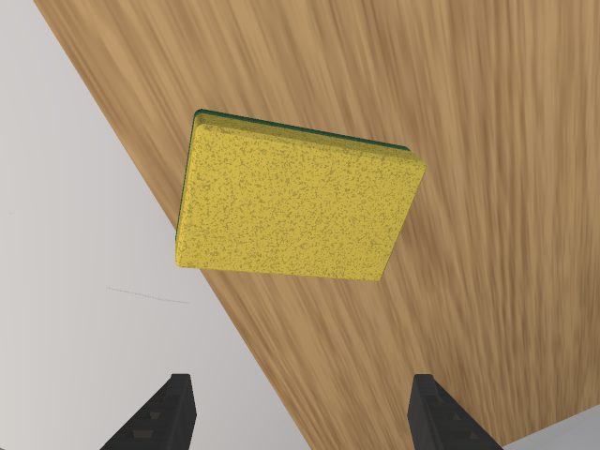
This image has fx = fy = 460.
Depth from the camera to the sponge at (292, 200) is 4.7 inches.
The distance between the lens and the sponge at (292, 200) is 4.7 inches.
